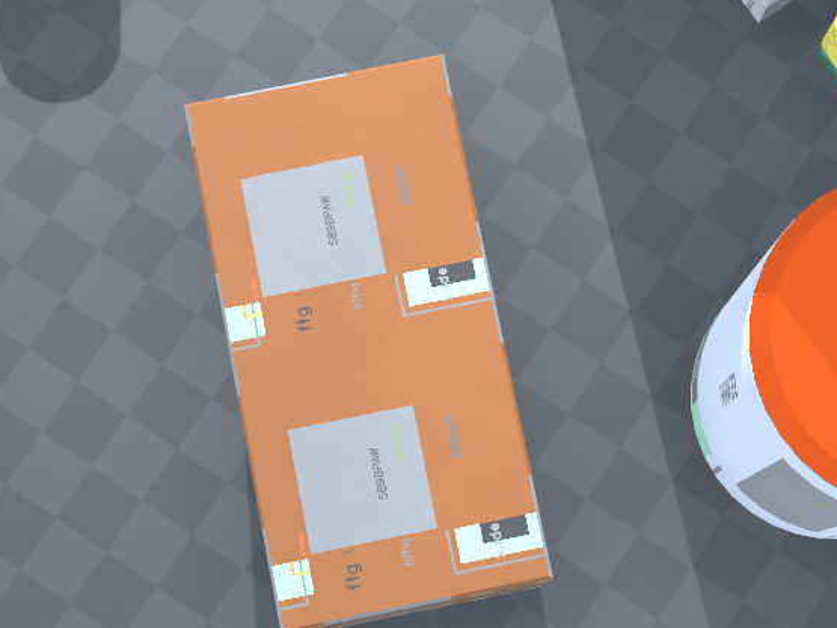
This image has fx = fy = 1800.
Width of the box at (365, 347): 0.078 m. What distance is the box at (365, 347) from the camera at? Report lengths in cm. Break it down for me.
Actual span ~ 7.8 cm (given)
Edges: (235, 371), (498, 319)
Apparent span = sqrt((498 - 235)**2 + (371 - 319)**2) = 268 px
Distance from the camera = focal length * actual span / apparent span = 1800 * 7.8 / 268 = 52.4 cm
